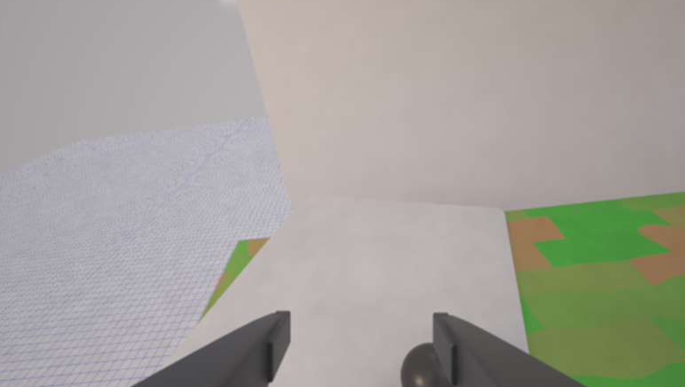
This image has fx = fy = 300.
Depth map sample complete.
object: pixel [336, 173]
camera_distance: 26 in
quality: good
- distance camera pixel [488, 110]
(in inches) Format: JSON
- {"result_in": 23}
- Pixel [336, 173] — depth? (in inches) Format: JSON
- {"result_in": 26}
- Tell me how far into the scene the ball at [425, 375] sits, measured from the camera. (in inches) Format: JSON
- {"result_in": 6.9}
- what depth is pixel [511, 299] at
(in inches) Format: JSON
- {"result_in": 9.9}
